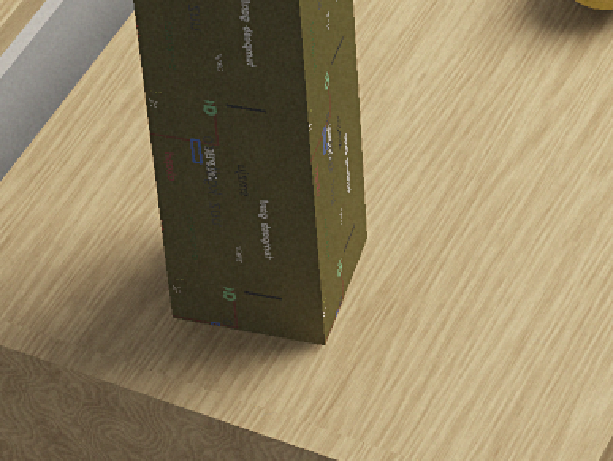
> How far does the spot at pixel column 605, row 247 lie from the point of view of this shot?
146 cm
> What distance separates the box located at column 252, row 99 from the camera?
133 cm
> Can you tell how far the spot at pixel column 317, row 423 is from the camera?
140 cm
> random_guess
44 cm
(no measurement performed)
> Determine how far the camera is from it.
140 cm
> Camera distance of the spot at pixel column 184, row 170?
137 cm
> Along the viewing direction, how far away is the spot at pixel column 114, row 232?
149 cm
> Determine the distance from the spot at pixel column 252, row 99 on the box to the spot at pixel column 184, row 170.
6 cm
